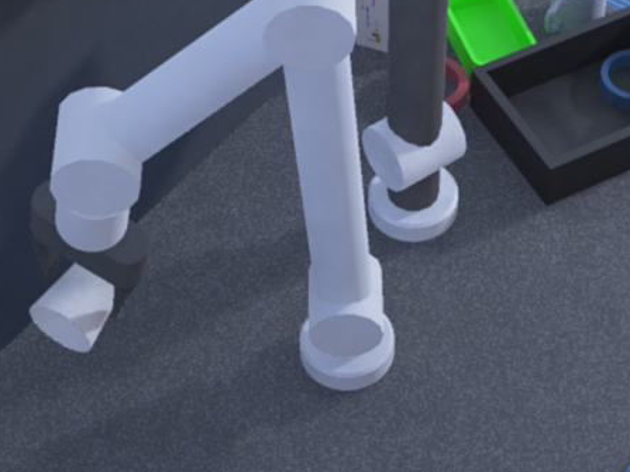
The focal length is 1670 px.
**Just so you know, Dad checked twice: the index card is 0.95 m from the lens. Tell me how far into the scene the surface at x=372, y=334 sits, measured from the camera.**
1.92 m

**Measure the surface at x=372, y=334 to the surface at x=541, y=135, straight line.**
0.46 m

